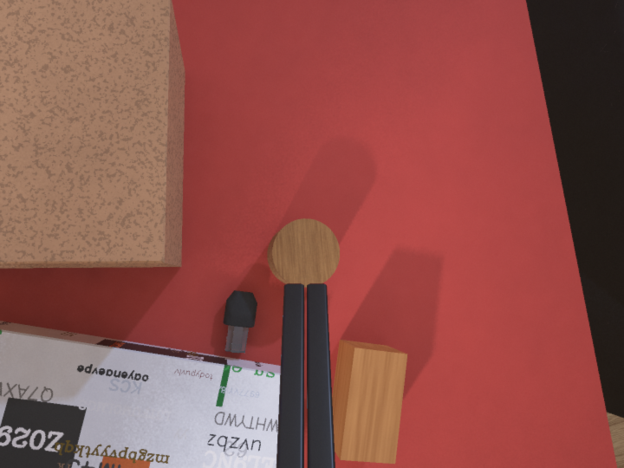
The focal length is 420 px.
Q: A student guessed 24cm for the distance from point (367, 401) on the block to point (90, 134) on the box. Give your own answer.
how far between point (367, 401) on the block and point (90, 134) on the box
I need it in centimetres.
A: about 19.4cm
